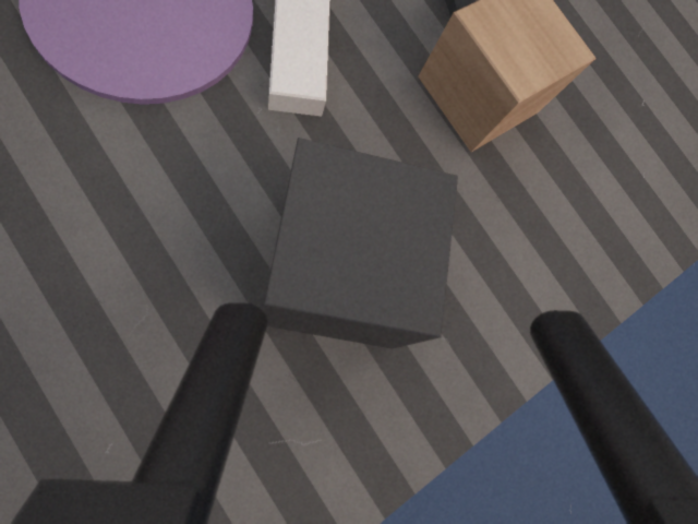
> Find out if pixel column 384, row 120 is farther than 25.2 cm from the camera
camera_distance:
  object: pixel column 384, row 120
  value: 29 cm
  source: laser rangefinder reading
Yep.
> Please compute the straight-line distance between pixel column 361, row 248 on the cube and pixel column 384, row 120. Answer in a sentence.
It comes to 12.3 cm.
